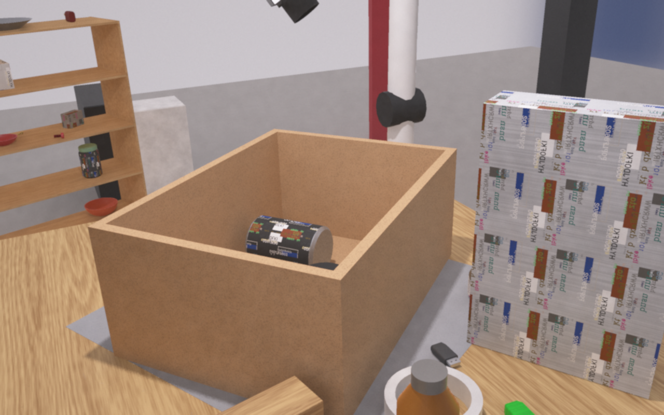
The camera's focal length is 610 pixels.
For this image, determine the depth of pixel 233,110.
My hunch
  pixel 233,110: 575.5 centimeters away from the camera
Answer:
That's 434.8 centimeters.
